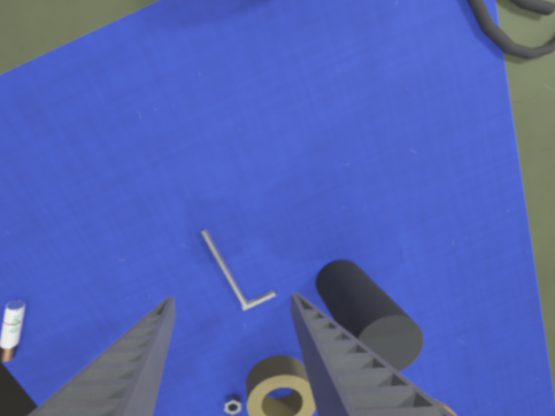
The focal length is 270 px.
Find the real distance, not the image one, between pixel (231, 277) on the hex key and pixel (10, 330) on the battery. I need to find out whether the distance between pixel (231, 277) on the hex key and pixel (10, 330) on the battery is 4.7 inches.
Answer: 6.2 inches.
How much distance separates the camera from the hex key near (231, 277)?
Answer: 7.6 inches.
